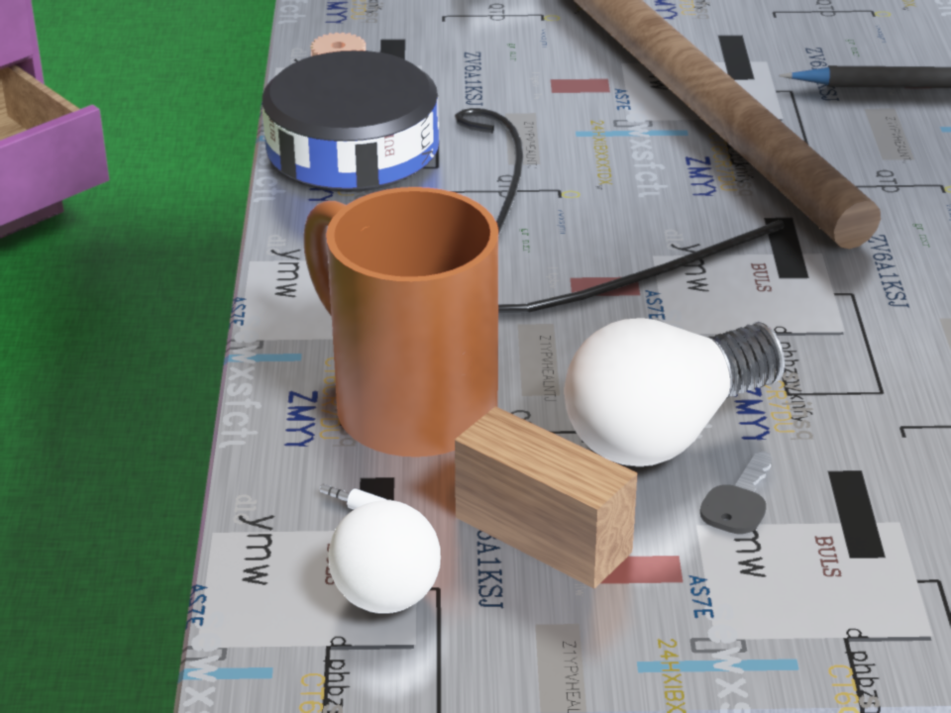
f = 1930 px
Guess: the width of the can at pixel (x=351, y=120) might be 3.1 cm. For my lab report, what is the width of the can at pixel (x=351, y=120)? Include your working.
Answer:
Depth: about 92.4 cm
Edges: (264, 121), (438, 121)
Size in pixels = 438 - 264 = 174 px
Real size = depth * size in pixels / focal length = 92.4 * 174 / 1930 = 8.3 cm
